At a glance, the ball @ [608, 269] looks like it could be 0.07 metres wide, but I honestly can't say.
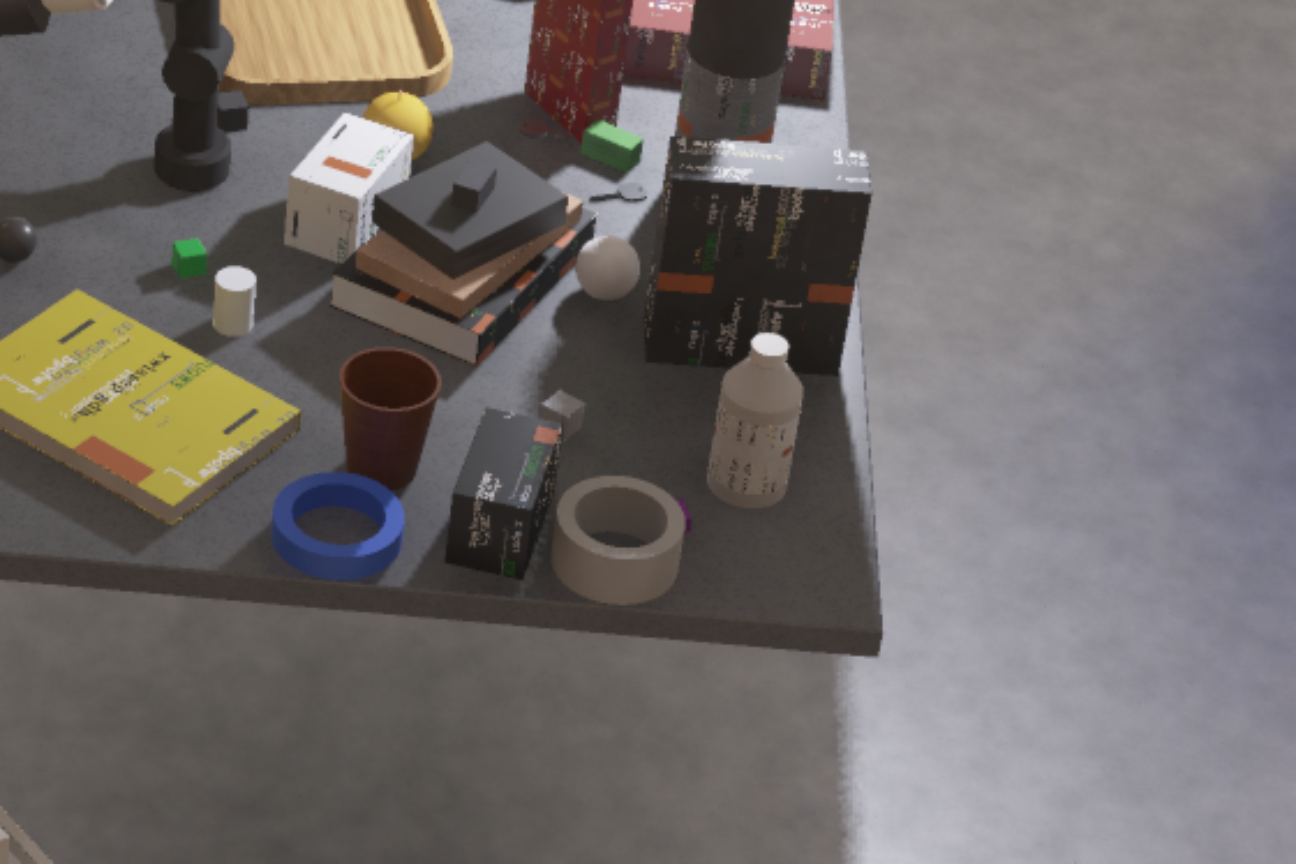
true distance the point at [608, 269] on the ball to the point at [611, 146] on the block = 0.22 metres.
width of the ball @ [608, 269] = 0.05 metres.
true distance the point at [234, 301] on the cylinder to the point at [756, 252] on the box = 0.44 metres.
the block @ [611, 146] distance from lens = 3.75 metres.
